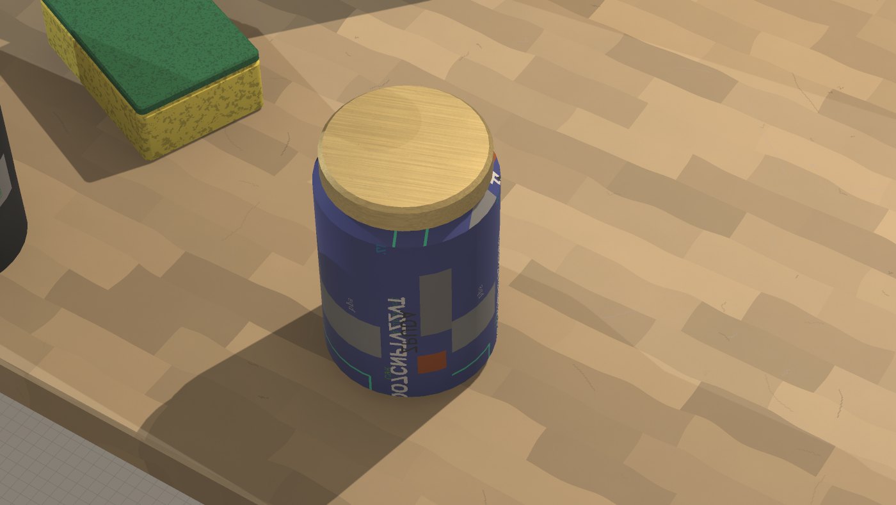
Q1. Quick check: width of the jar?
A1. 8cm

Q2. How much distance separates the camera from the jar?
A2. 90.2cm

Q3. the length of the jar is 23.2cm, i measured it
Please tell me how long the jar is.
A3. 23.2cm

